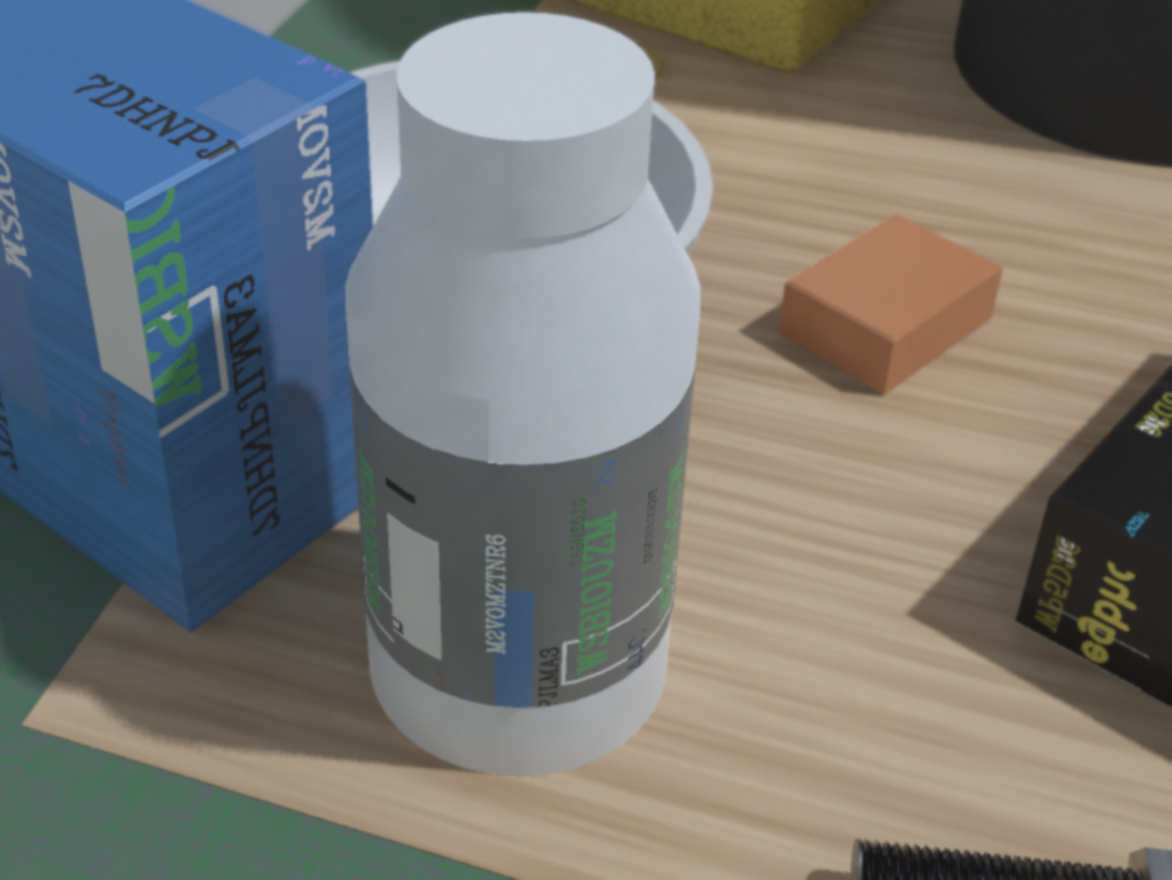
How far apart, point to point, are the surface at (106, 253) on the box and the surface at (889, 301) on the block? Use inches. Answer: 5.9 inches
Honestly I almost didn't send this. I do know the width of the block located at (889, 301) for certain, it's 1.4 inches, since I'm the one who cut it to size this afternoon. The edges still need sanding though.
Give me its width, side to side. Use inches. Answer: 1.4 inches
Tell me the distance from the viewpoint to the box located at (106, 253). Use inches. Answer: 8.9 inches
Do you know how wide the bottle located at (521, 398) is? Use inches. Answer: 1.7 inches
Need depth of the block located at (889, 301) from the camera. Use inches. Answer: 12.2 inches
